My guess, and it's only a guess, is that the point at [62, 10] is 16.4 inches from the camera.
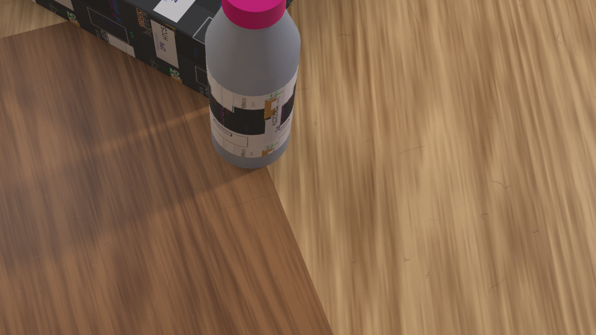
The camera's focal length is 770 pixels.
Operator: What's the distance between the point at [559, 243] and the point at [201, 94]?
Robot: 9.3 inches
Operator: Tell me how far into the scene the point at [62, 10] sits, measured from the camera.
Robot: 19.5 inches
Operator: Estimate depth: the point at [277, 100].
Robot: 15.8 inches
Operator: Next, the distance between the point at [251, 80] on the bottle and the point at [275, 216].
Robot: 4.1 inches
